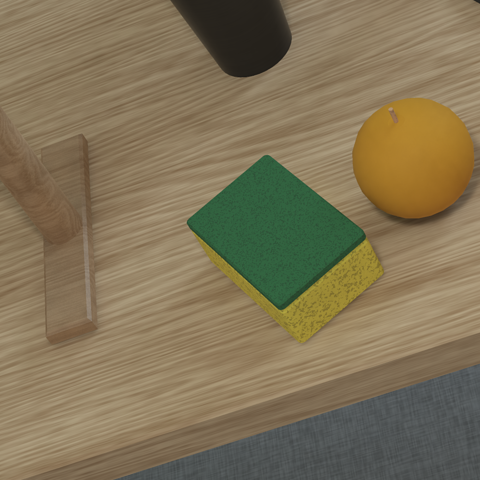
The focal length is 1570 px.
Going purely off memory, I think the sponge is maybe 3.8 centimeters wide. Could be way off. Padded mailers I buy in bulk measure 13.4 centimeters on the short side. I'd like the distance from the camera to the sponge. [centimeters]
85.6 centimeters
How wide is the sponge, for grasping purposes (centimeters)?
7.1 centimeters
